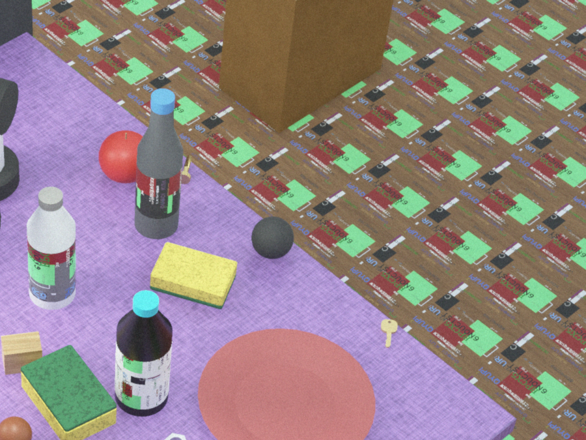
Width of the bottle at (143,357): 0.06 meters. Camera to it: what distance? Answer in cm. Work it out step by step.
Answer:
Real size ≈ 6.0 cm (from the question)
Opposite edges: (116, 352), (171, 354)
Size in pixels = √((171 - 116)² + (354 - 352)²) = 55 px
Focal length ≈ 1630 px
Distance = focal length · real size / size in pixels = 1630 · 6.0 / 55 = 177.8 cm
